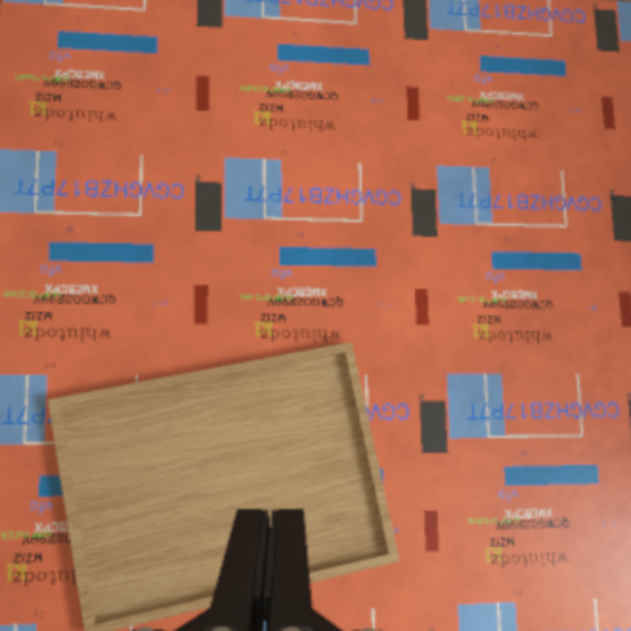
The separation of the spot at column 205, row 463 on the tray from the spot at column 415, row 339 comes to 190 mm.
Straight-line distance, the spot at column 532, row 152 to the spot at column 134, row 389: 383 mm.
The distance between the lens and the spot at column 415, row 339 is 465 mm.
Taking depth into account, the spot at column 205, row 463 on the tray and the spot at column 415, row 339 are 190 mm apart.
